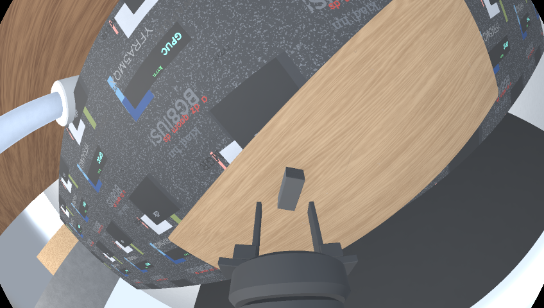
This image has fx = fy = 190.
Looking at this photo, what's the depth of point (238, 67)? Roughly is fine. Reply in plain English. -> In camera coordinates, point (238, 67) has a depth of 7 inches.
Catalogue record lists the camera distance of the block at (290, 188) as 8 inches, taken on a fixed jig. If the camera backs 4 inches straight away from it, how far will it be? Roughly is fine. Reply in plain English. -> It works out to 12 inches.
